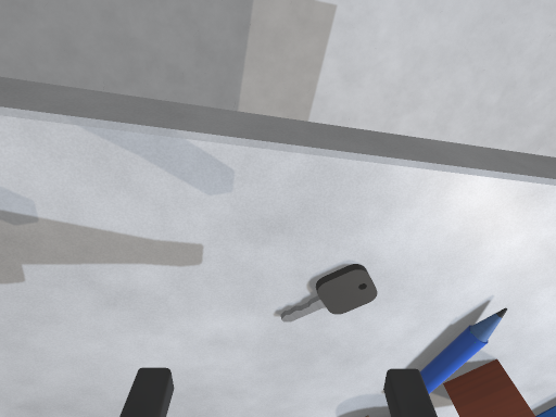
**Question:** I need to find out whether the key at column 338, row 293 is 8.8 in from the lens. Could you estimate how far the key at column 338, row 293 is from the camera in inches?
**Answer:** 6.9 in

